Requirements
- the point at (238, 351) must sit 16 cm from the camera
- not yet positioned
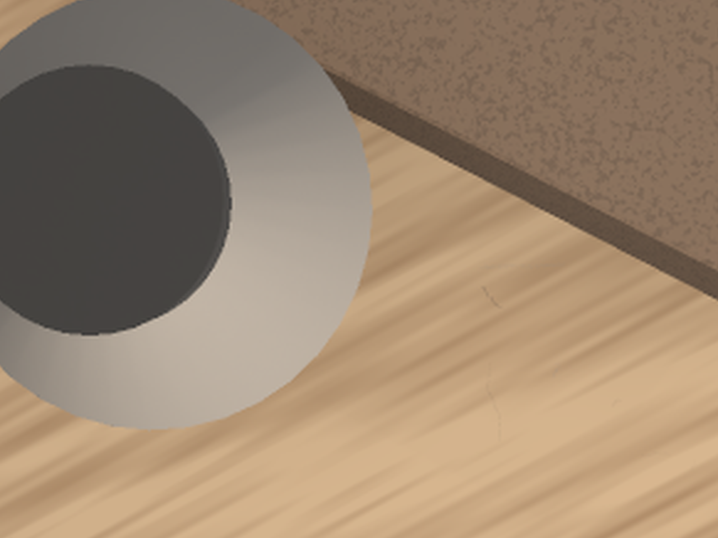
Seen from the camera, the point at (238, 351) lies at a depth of 20 cm.
